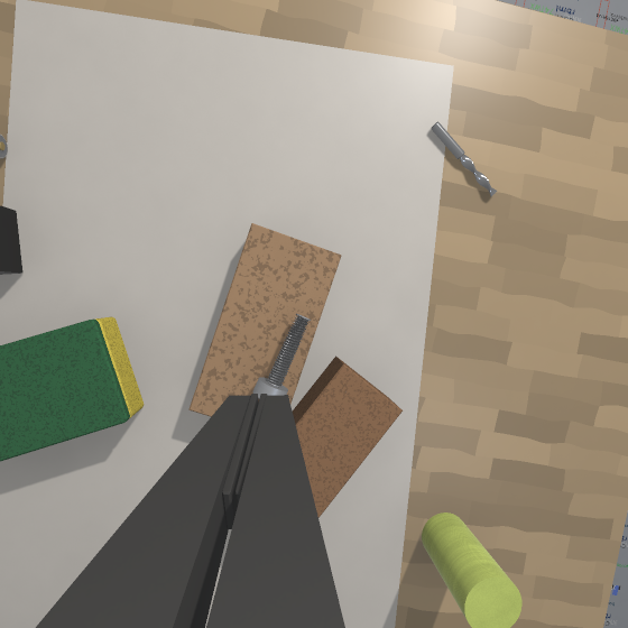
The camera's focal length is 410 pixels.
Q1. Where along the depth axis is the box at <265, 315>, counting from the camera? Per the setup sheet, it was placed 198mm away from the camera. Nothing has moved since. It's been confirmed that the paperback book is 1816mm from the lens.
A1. 198mm

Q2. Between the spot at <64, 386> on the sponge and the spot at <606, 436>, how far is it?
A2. about 291mm

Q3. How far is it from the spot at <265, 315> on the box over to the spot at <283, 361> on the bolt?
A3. about 25mm

